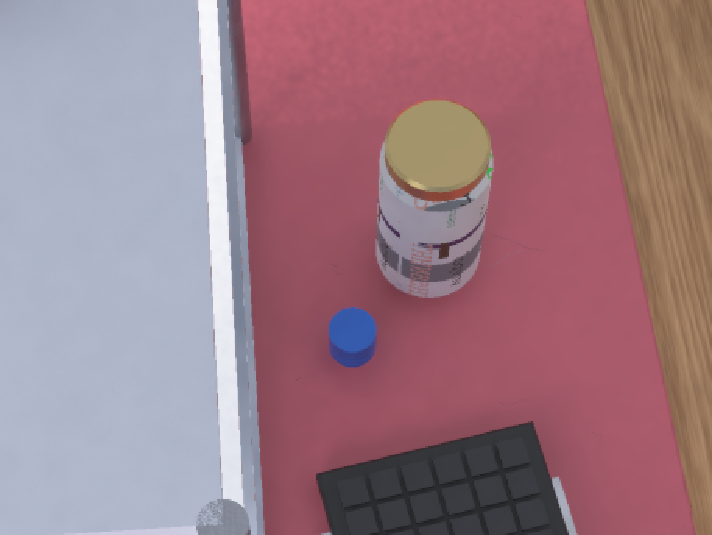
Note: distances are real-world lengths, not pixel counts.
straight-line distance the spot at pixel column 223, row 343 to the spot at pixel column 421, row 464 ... 40.6 cm
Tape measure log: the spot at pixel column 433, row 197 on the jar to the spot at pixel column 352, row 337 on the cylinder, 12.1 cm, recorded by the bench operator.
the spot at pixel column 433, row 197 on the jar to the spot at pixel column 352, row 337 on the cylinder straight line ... 12.1 cm
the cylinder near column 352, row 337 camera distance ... 113.7 cm
